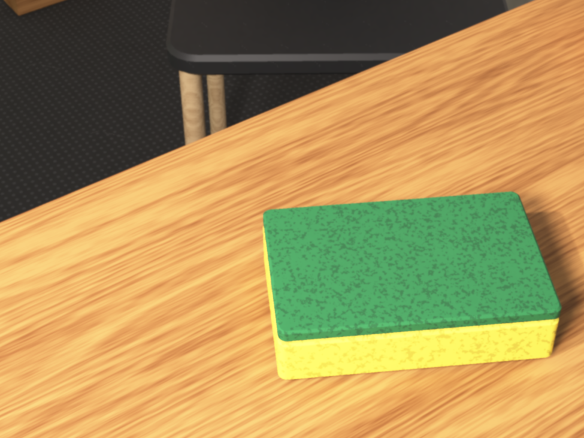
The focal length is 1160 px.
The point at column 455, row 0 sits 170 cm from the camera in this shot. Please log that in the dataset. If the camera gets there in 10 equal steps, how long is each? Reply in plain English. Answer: That would be 17 cm.
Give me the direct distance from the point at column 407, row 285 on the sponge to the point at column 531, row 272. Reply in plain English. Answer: Straight-line distance, the point at column 407, row 285 on the sponge to the point at column 531, row 272: 5.7 cm.
